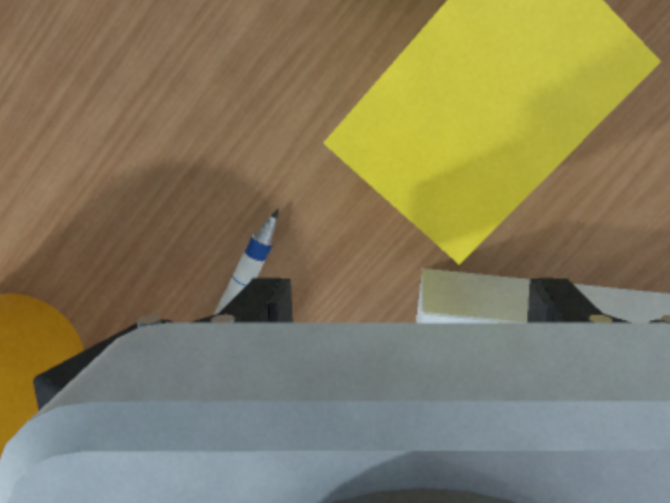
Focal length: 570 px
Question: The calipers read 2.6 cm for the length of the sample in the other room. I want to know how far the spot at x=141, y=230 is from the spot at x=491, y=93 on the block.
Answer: ~17.7 cm

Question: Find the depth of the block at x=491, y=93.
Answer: ~15.9 cm

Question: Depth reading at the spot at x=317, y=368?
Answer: ~6.5 cm

